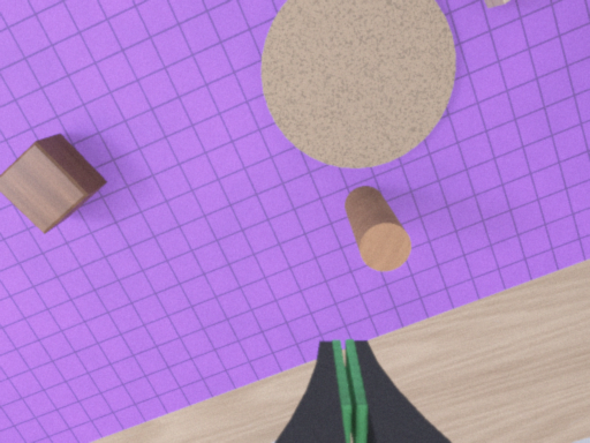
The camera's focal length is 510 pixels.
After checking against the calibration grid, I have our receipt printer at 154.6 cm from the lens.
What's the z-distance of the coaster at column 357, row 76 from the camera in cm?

25.1 cm.

